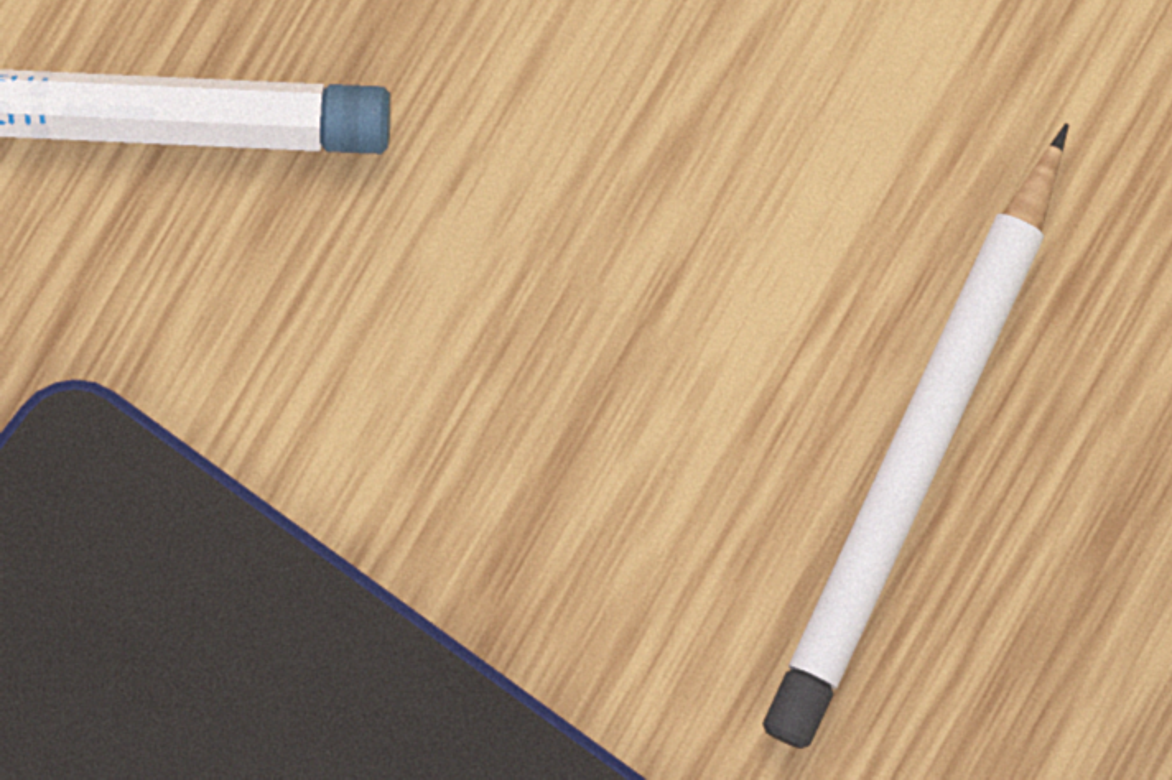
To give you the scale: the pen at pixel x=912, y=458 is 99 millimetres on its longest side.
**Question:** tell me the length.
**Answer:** 99 millimetres

